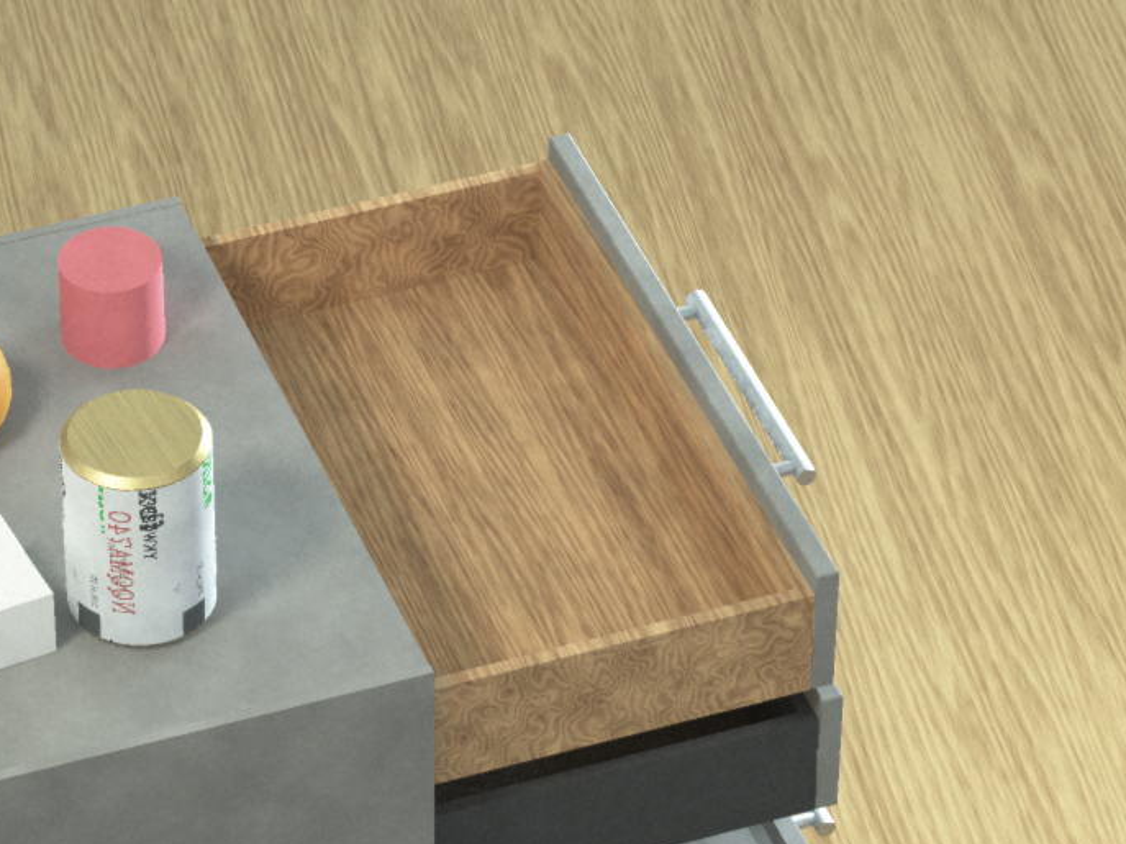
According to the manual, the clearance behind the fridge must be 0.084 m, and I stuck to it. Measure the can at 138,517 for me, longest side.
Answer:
Roughly 0.13 m.
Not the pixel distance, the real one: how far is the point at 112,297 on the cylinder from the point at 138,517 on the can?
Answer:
Roughly 0.22 m.
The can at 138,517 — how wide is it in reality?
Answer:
Roughly 0.07 m.
